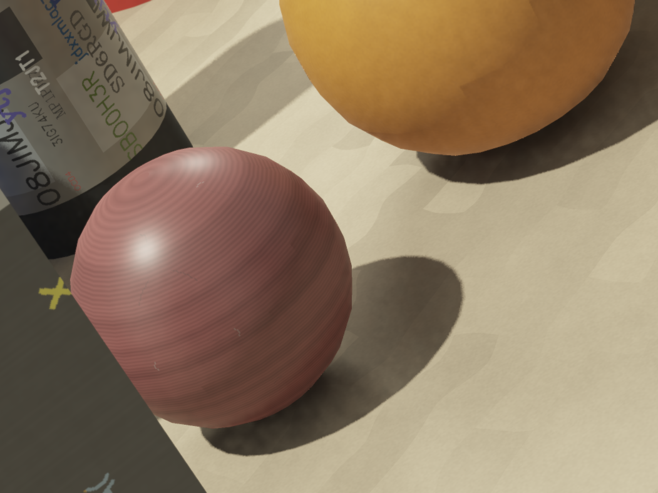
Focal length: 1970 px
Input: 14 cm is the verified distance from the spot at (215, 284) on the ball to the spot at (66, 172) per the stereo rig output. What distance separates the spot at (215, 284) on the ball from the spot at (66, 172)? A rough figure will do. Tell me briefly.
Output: Based on your figure, 14 cm.
